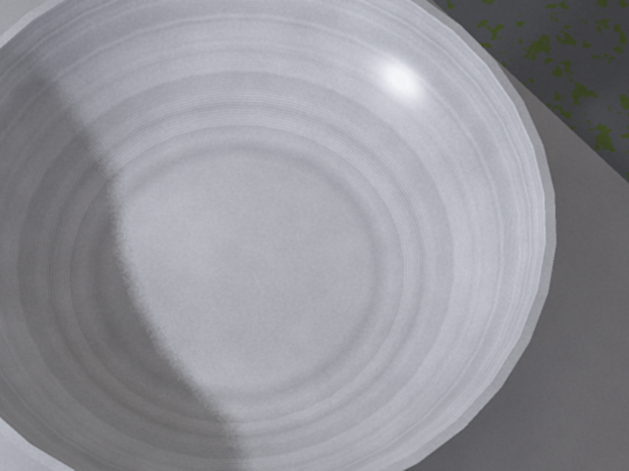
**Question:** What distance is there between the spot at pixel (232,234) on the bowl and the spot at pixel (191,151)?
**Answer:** ~3.2cm

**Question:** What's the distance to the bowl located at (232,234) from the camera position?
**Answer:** ~60cm

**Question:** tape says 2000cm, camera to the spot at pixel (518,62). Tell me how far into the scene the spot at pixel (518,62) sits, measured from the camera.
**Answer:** I think there's been a mix-up: it looks like 124.7cm, not 2000cm.

